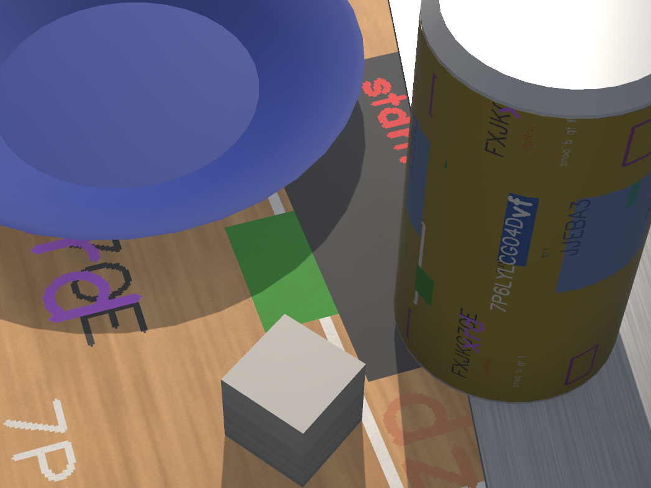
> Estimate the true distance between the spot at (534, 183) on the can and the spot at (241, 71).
18.2 cm
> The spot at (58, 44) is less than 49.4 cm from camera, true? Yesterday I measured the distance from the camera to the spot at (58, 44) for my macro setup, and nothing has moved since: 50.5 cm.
no
